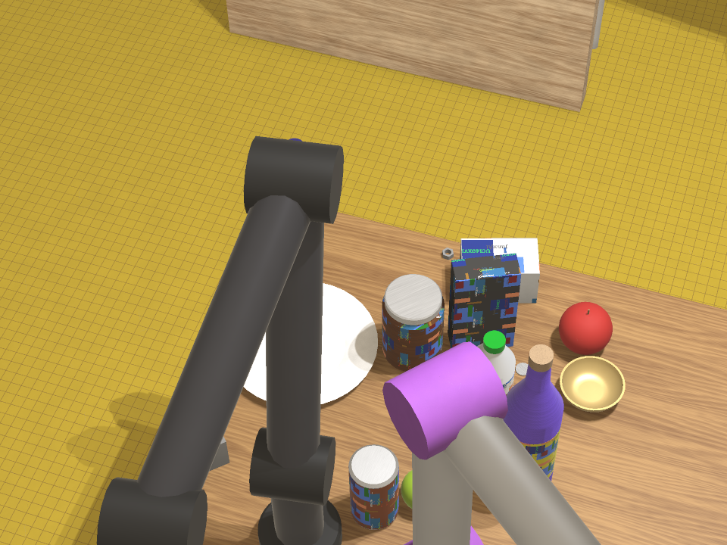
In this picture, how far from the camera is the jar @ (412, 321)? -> 2.06 m.
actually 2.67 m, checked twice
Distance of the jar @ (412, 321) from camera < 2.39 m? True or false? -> False.
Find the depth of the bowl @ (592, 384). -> 2.77 m.
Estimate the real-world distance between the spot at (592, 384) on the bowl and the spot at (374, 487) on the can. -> 0.53 m.
